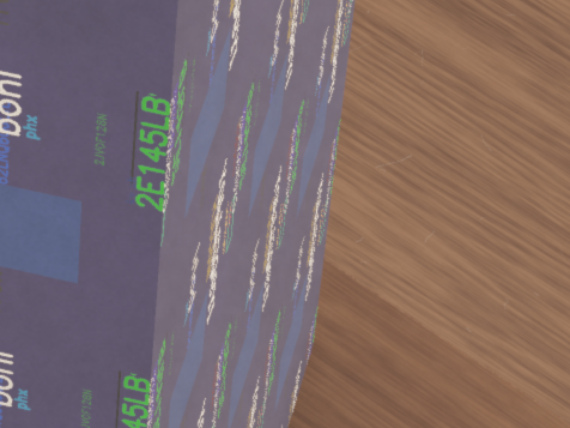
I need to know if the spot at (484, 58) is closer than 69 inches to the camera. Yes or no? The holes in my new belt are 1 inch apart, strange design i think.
No
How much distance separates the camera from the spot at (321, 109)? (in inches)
Seen from the camera, the spot at (321, 109) lies at a depth of 27 inches.
